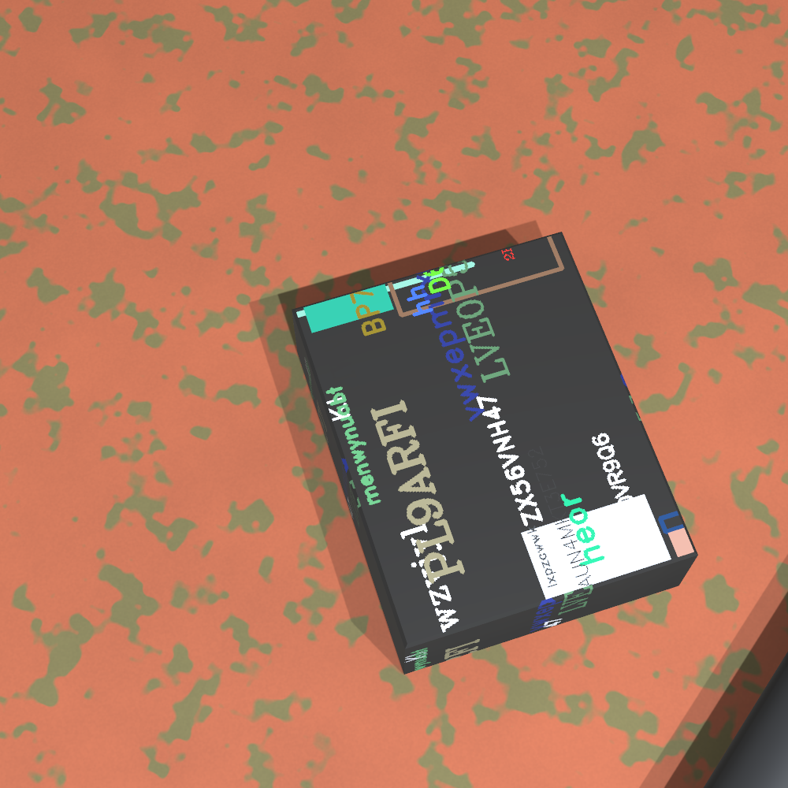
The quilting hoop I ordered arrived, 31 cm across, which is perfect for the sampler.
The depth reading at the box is 36.4 cm.
